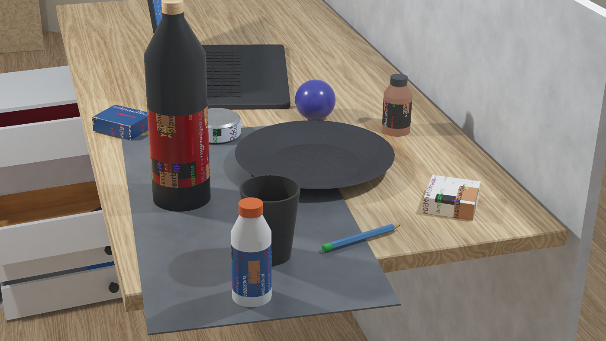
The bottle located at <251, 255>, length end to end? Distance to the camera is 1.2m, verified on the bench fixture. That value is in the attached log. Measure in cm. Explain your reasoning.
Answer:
Distance ~ 120.0 cm, as given
Edges: (251, 197), (251, 307)
Span in pixels = 307 - 197 = 110 px
Focal length ~ 980 px
Actual span = distance * span in pixels / focal length = 120.0 * 110 / 980 = 13.5 cm
